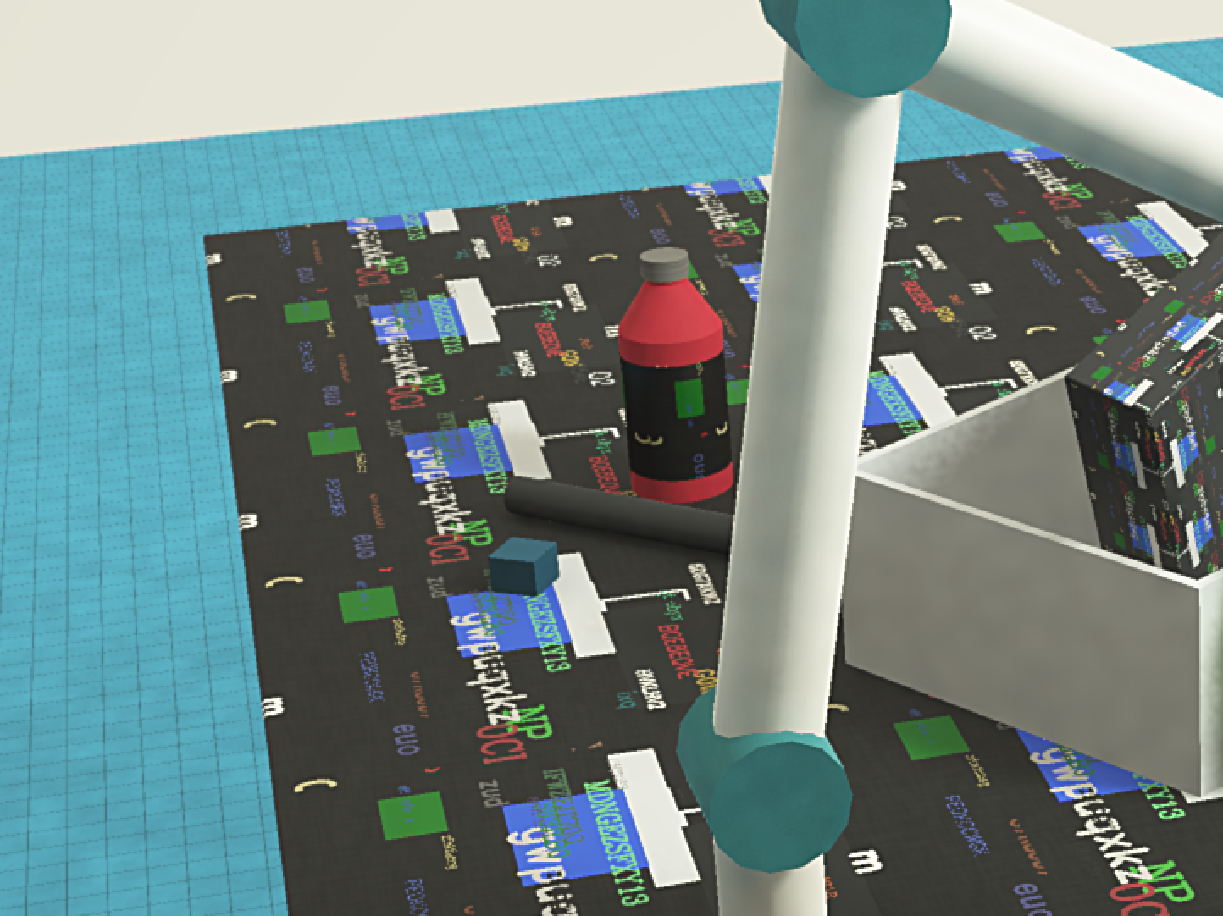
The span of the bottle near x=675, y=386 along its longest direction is 0.16 metres.
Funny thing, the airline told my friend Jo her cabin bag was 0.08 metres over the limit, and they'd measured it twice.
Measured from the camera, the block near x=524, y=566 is 1.88 metres away.
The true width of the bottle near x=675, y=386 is 0.06 metres.
